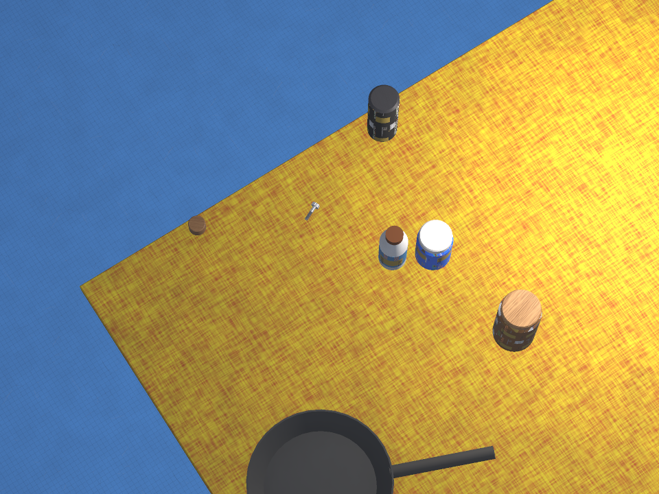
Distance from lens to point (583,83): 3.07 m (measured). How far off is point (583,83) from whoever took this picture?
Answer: 3.07 m
